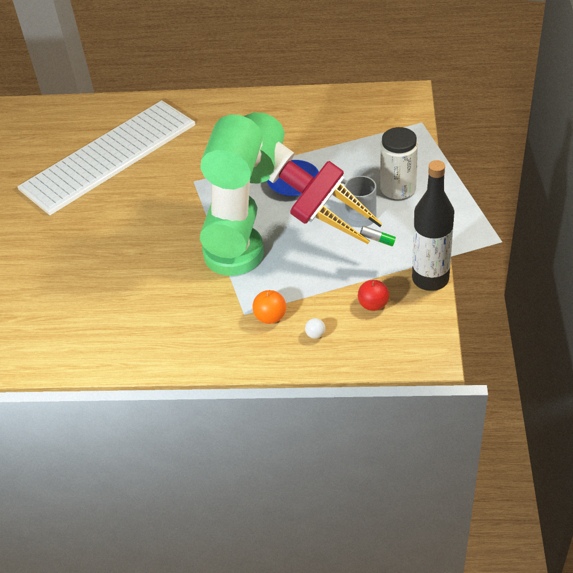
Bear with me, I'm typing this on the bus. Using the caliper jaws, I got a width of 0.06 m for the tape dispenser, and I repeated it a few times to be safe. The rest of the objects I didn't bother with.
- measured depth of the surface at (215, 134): 1.86 m.
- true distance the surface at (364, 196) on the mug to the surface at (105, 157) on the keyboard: 0.66 m.
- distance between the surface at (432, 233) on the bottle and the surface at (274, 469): 0.54 m.
